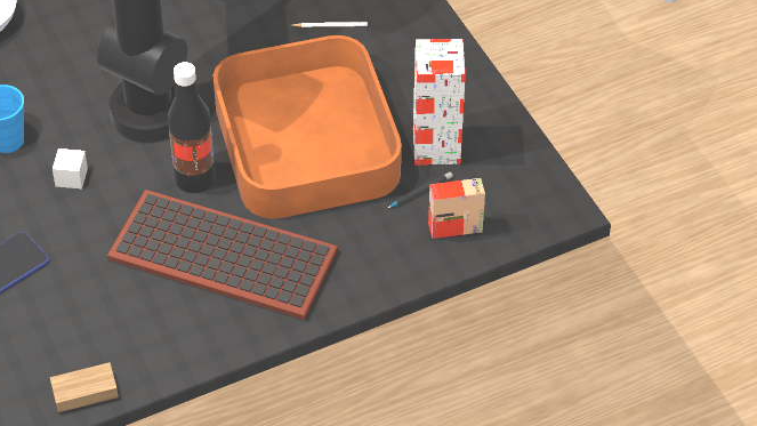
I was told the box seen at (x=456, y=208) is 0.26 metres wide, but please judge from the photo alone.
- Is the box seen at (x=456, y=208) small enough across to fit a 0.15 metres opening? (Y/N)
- Y.
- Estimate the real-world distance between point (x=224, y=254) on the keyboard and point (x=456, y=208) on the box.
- 0.33 metres.
